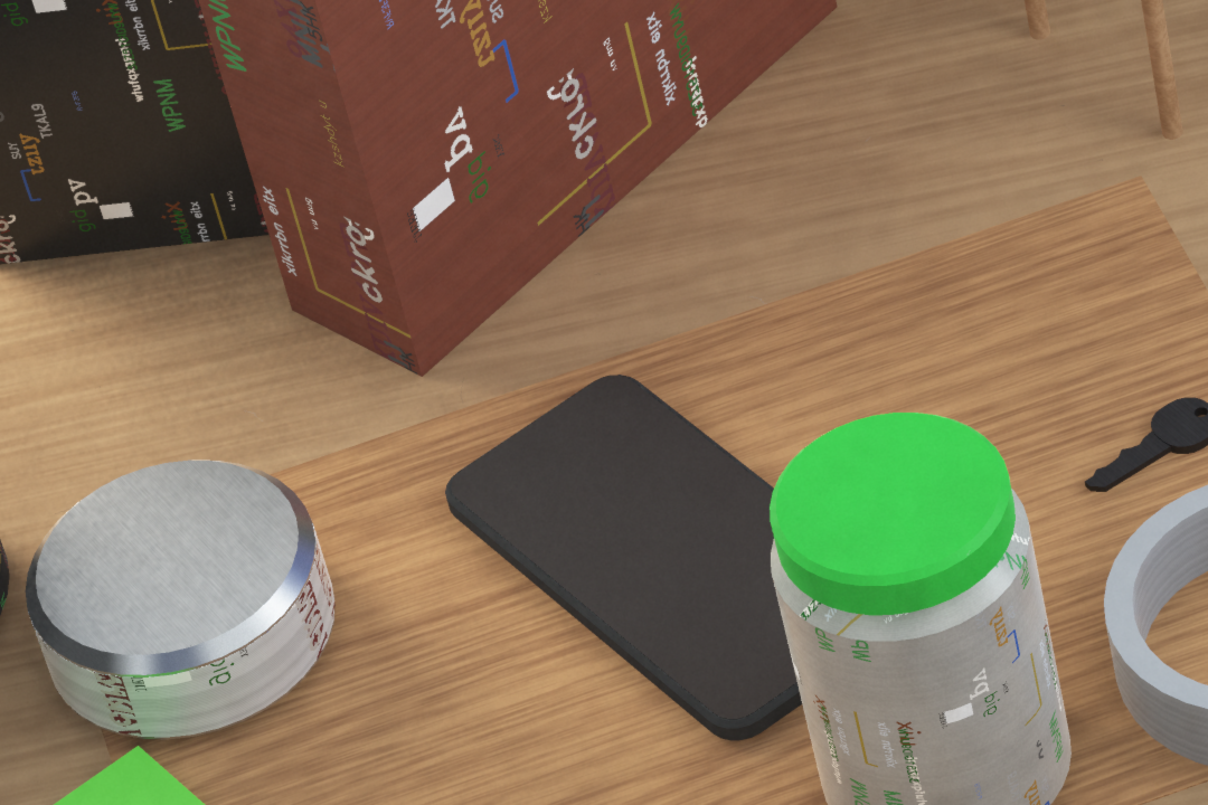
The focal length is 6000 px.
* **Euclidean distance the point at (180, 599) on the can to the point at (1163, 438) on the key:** 0.28 m
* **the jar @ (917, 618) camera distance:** 1.56 m
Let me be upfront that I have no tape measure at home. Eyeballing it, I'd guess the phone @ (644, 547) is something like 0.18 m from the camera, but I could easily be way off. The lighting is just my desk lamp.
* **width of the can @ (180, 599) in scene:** 0.08 m
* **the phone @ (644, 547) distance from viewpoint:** 1.72 m
